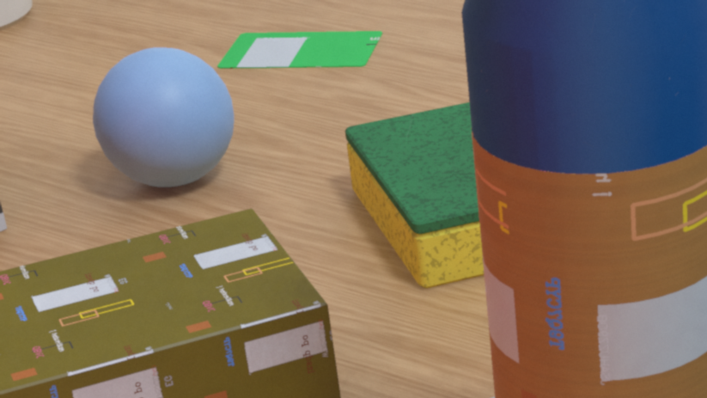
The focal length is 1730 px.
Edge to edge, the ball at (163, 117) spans 0.065 metres.
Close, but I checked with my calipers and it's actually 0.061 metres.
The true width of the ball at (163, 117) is 0.061 metres.
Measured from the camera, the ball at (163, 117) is 0.752 metres away.
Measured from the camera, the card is 0.93 metres away.
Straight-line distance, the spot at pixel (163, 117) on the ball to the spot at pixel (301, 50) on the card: 0.191 metres.
